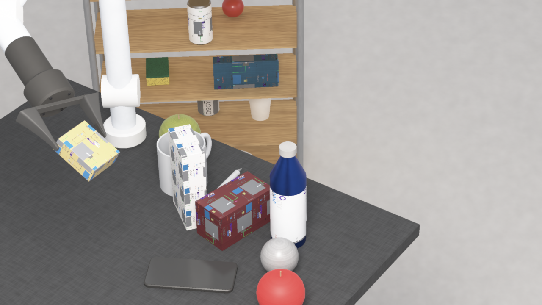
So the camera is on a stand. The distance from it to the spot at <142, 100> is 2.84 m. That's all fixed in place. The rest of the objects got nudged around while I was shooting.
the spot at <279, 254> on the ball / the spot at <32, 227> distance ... 0.38 m.
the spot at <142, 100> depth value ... 2.84 m.
